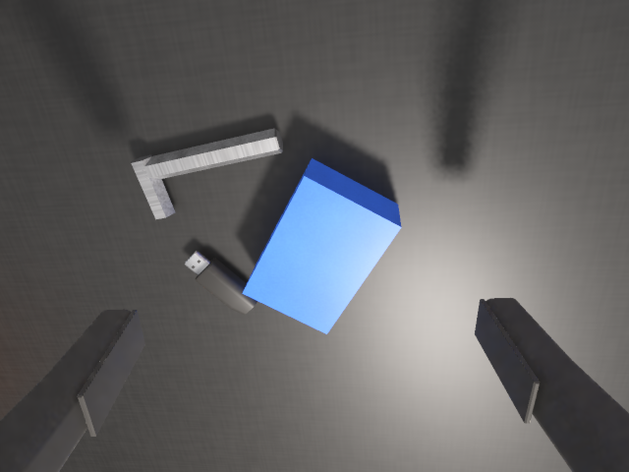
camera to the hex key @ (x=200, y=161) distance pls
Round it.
0.14 meters.

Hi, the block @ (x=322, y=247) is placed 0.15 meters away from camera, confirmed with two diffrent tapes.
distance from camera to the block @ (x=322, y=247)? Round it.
0.15 meters.

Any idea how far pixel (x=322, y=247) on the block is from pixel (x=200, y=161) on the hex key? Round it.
0.05 meters.

